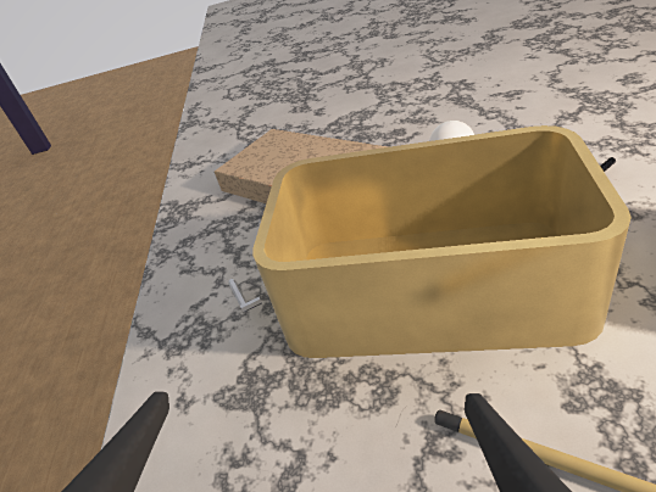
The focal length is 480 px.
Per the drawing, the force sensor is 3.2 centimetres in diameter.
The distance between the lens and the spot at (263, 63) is 78 centimetres.
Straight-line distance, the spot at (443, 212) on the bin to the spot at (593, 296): 13 centimetres.
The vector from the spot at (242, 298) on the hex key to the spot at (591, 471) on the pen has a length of 23 centimetres.
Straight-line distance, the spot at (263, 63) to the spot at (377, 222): 52 centimetres.
